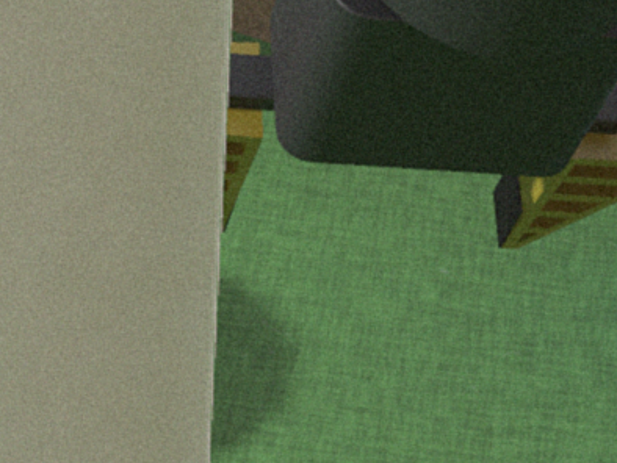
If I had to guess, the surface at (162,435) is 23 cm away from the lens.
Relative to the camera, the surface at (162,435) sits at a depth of 19 cm.
